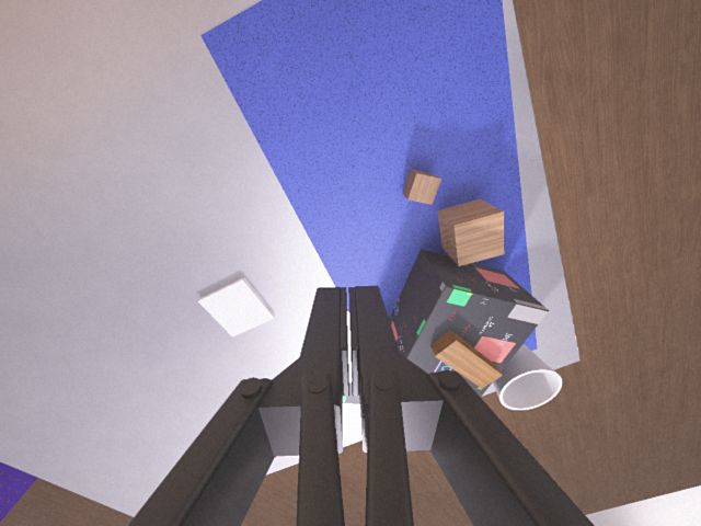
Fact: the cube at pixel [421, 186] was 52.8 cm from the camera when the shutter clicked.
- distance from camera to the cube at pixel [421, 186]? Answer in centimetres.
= 52.8
